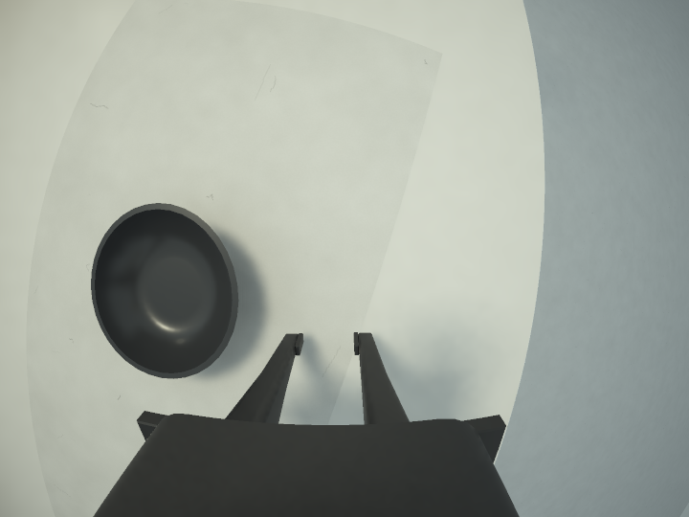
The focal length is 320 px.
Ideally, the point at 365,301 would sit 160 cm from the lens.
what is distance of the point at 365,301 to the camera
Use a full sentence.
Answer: The distance from the camera to the point at 365,301 is 16.6 cm.
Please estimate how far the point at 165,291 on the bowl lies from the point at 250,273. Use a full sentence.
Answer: The direct distance between the point at 165,291 on the bowl and the point at 250,273 works out to 5.1 cm.
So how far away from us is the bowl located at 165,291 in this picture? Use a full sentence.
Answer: The camera is separated from the bowl located at 165,291 by 15.4 cm.
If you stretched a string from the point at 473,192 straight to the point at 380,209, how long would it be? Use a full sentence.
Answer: The straight-line distance between the point at 473,192 and the point at 380,209 is 5.7 cm.
